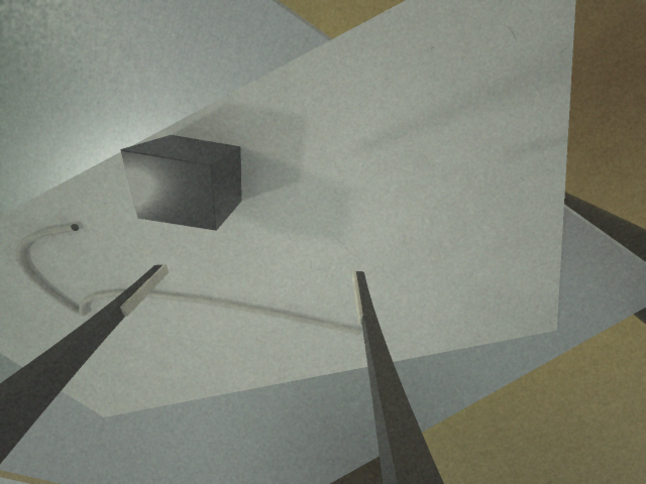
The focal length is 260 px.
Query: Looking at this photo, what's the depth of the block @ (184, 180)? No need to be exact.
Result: 6in
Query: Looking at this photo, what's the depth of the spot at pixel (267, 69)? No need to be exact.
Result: 7in
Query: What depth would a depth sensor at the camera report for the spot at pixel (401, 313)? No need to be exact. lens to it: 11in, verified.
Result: 11in
